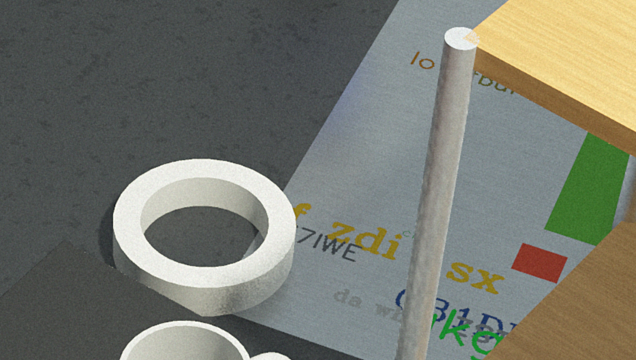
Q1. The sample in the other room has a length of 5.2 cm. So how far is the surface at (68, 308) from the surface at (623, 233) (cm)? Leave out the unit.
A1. 34.9

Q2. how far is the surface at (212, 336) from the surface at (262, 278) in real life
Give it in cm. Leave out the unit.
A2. 16

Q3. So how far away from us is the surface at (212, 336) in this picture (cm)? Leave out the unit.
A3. 101.6

